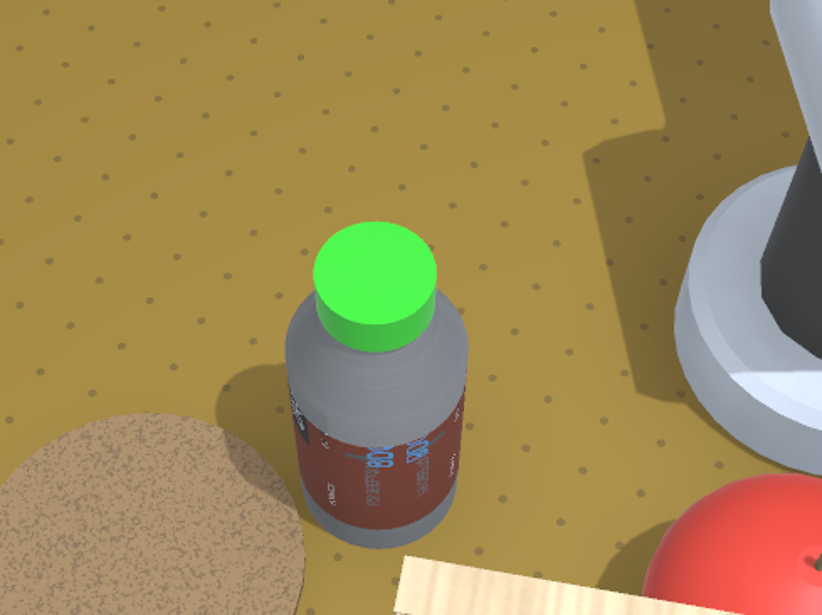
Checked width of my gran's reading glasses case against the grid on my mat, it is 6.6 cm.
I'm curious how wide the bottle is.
4.6 cm

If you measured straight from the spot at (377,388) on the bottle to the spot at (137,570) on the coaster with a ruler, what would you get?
11.5 cm

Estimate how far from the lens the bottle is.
37.3 cm

